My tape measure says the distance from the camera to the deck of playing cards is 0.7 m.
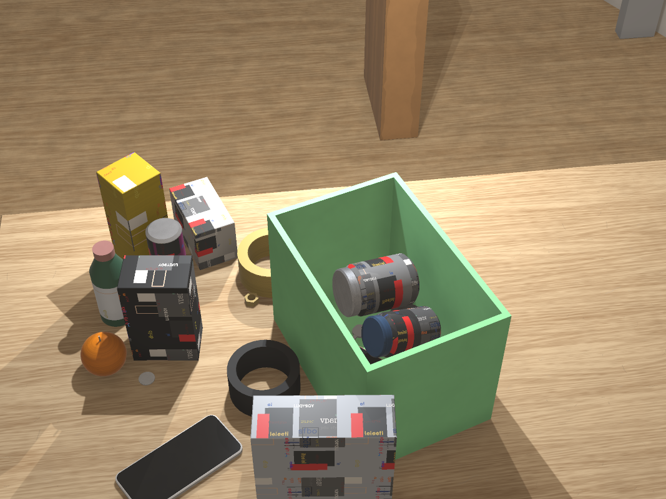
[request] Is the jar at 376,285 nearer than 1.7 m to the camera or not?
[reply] Yes.
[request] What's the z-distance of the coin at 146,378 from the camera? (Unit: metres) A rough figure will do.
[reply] 1.4 m.
